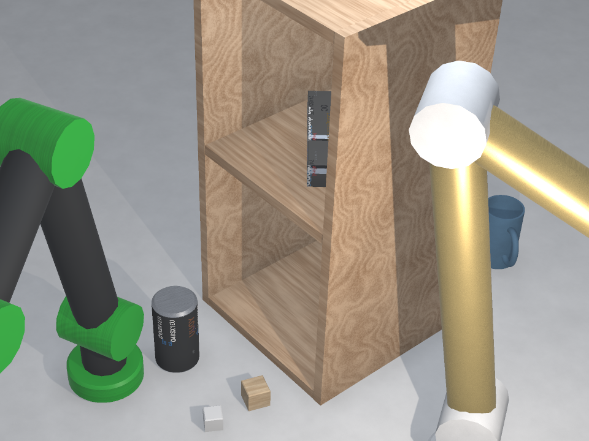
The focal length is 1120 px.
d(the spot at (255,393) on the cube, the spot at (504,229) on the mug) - 0.51 m
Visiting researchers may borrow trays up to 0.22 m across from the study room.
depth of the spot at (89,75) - 2.29 m
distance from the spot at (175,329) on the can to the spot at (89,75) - 0.87 m
